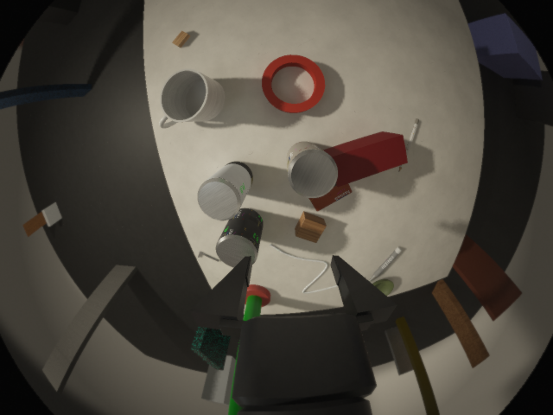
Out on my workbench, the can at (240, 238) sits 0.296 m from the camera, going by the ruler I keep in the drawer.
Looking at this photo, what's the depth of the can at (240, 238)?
It's 0.296 m away.
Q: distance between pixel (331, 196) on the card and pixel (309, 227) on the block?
I get 0.078 m.
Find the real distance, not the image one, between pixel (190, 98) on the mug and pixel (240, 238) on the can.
I get 0.28 m.
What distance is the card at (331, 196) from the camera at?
It's 0.375 m away.
